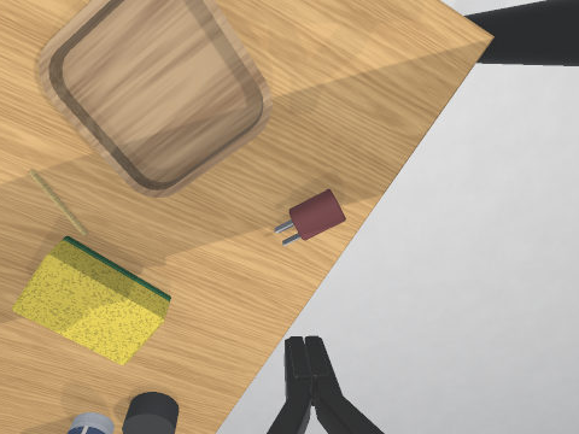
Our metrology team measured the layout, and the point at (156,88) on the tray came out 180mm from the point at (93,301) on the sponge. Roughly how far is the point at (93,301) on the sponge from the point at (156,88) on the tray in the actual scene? 180mm.
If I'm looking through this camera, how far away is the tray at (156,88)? ~234mm.
